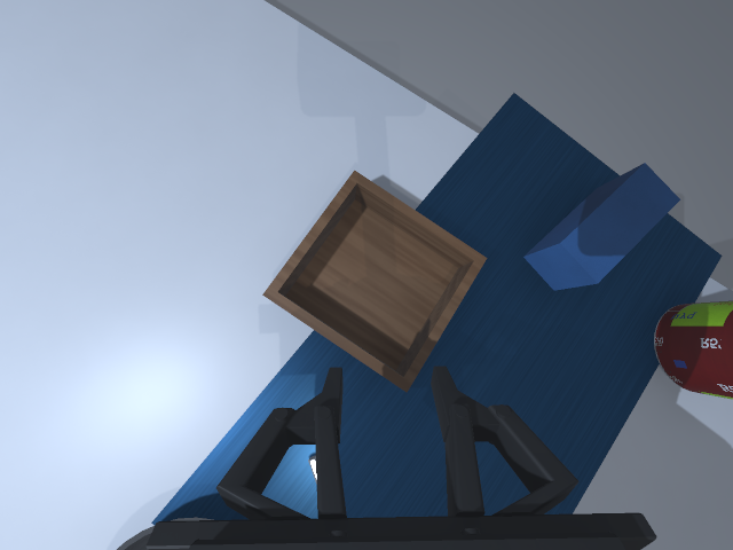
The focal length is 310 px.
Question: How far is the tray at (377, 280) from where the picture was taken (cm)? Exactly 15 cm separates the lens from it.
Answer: Based on your figure, 15 cm.

